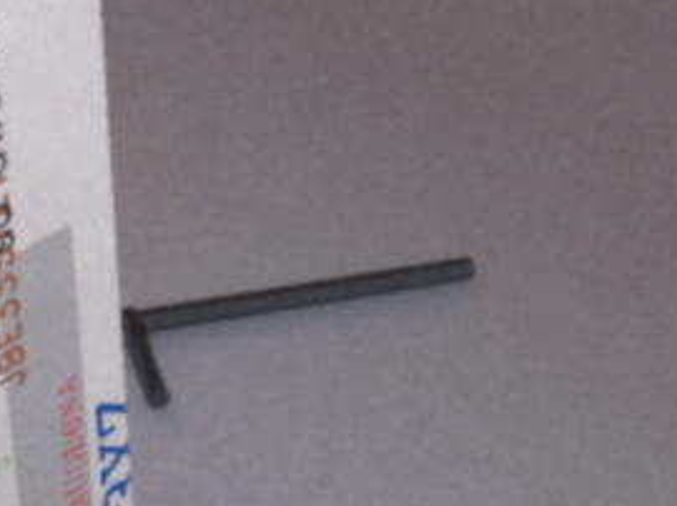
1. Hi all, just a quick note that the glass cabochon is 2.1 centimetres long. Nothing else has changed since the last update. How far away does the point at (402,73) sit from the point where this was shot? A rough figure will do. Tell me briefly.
32 centimetres from the camera.
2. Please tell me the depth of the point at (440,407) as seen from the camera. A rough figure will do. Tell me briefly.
24 centimetres.
